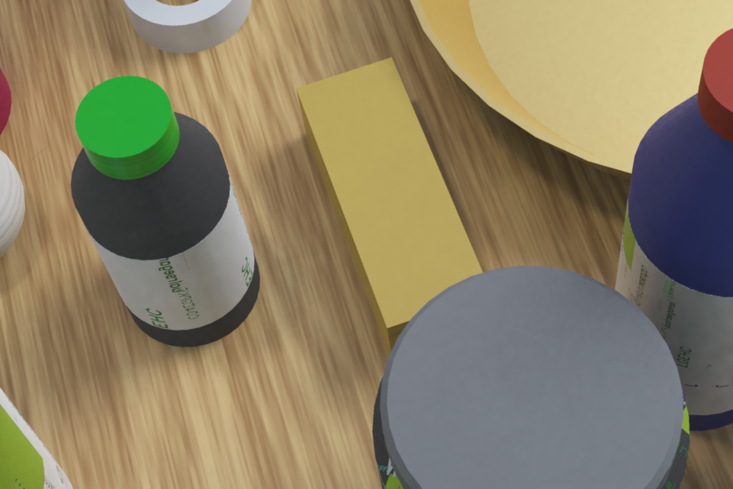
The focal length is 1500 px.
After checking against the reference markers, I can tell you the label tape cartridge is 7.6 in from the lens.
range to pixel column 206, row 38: 23.9 in
